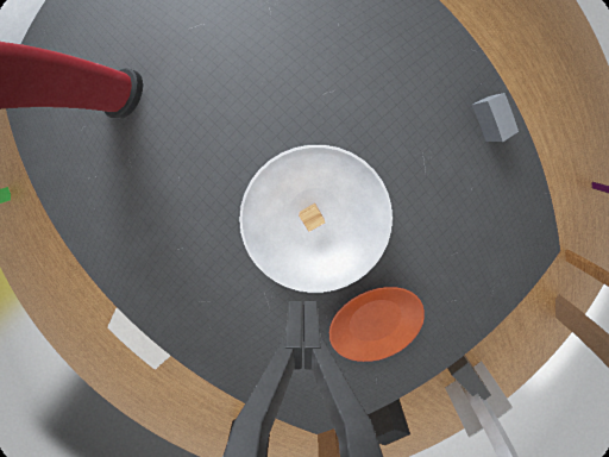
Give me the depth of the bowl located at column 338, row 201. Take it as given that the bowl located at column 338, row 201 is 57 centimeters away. 57 centimeters
